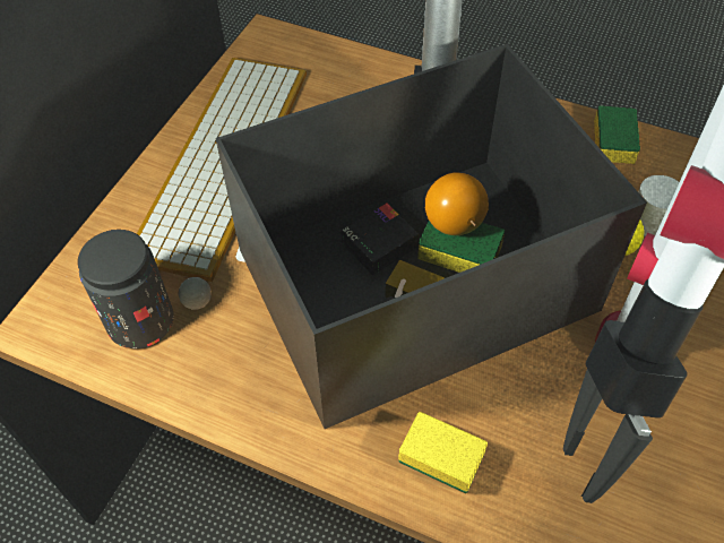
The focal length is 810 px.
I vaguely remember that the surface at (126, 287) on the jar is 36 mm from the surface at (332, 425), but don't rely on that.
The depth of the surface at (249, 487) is 1769 mm.
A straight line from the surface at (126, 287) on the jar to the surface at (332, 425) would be 294 mm long.
